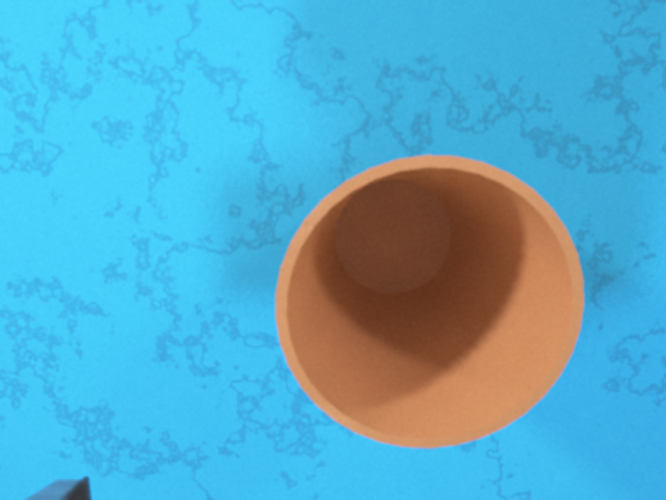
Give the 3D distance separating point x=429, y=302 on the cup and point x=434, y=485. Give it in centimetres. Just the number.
10.5
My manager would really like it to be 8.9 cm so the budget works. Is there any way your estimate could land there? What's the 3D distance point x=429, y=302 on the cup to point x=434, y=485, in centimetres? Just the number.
10.5
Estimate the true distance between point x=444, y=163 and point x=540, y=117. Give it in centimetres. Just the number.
11.6
